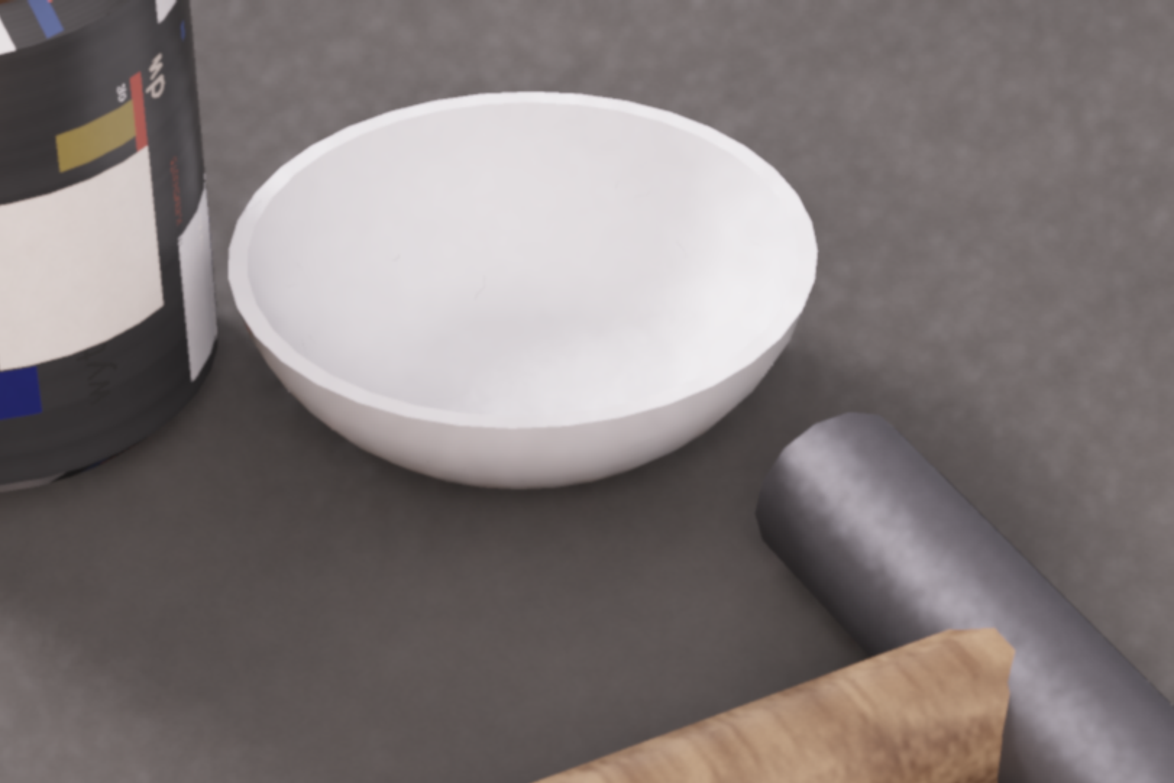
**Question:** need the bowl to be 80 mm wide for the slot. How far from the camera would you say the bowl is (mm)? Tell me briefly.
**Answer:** The scene depth at the bowl is 639 mm.

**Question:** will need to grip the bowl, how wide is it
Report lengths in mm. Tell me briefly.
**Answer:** Width-wise, the bowl comes in at 91 mm.

